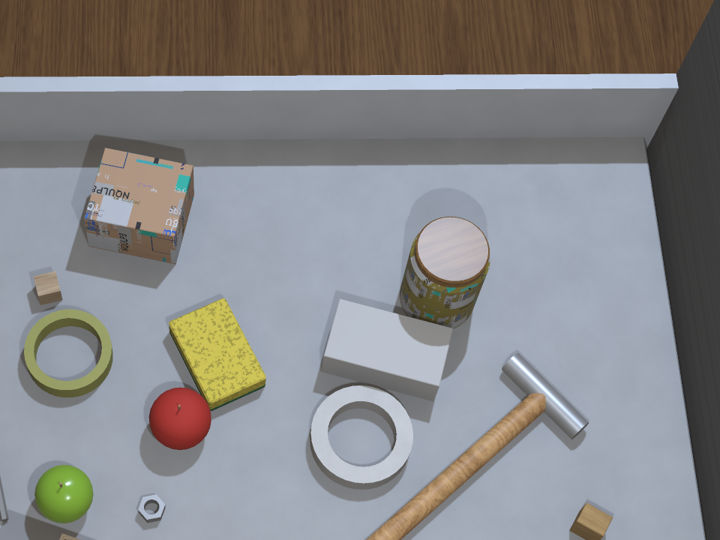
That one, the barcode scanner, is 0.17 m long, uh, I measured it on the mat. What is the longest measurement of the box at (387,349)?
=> Around 0.13 m, longest side.
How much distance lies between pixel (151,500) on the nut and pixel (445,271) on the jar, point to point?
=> Around 0.4 m, point to point.
